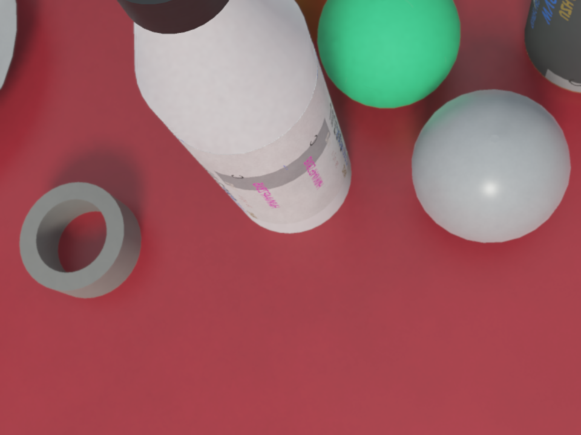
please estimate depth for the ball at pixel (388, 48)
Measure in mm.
The ball at pixel (388, 48) sits 267 mm from the camera.

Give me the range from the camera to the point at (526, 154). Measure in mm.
Along the camera's viewing axis, the point at (526, 154) is 244 mm out.

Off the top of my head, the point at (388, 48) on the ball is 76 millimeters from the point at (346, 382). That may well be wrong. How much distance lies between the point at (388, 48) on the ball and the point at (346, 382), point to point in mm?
The distance from the point at (388, 48) on the ball to the point at (346, 382) is 130 mm.

